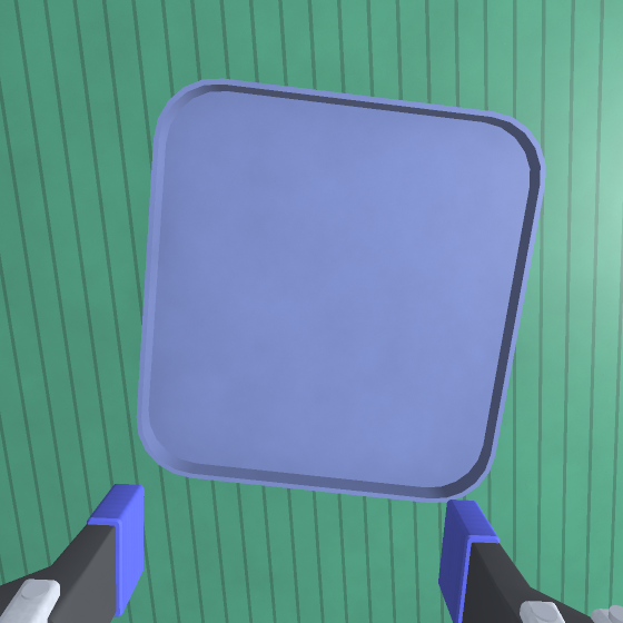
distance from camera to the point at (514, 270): 34.8 cm
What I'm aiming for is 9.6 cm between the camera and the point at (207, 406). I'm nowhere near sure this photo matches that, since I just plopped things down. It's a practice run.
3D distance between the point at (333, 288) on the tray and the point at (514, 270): 12.7 cm
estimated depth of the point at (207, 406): 36.3 cm
